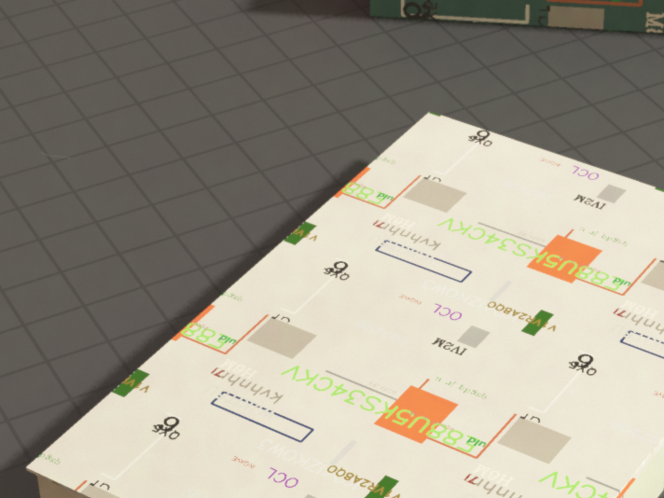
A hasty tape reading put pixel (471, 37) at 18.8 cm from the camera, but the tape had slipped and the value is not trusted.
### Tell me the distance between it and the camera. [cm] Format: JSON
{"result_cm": 76.3}

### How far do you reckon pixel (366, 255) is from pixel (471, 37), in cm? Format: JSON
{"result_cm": 16}

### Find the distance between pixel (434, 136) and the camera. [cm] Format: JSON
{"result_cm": 67.9}

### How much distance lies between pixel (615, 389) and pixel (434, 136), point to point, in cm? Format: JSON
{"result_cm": 13.3}

